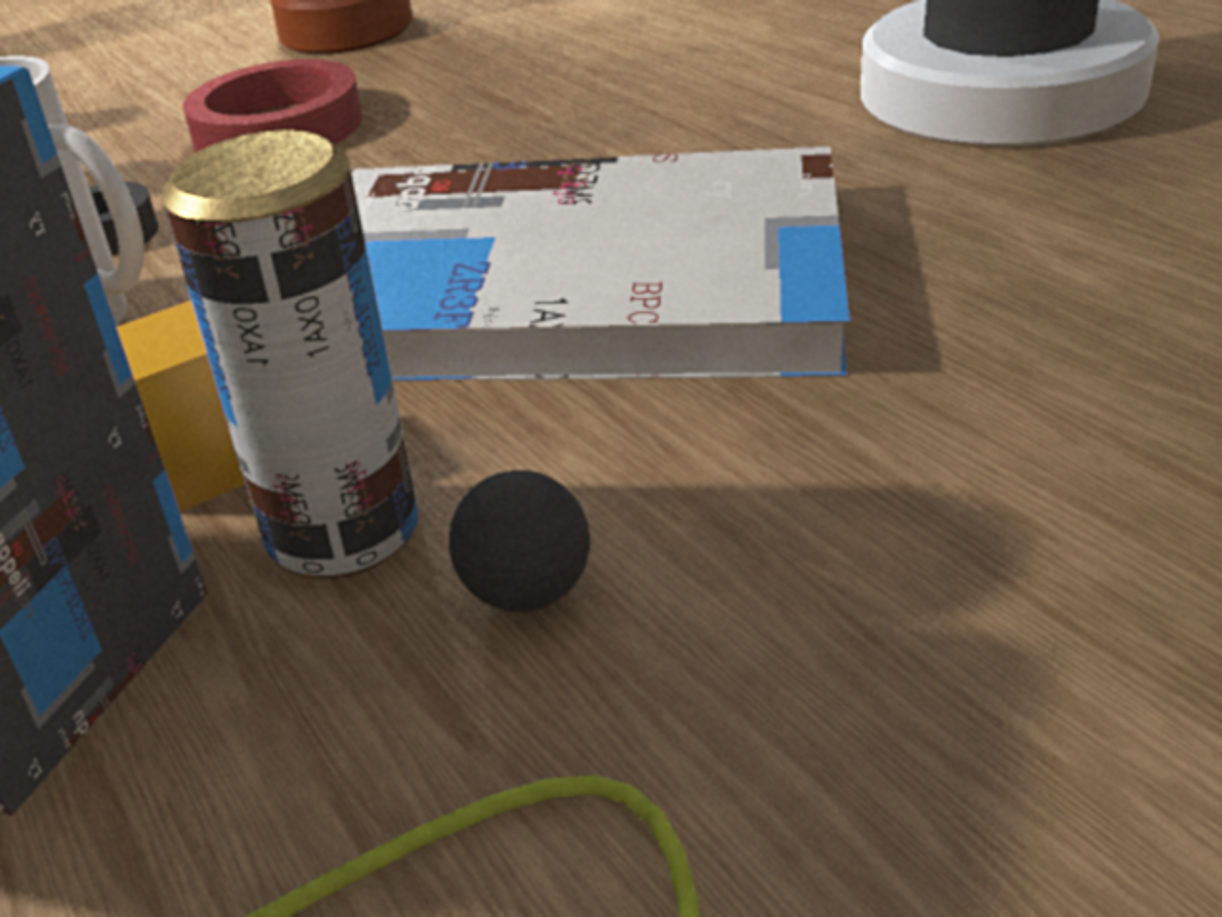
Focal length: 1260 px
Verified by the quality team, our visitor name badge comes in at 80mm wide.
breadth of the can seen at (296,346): 51mm
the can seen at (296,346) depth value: 355mm
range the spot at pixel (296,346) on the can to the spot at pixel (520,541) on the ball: 84mm
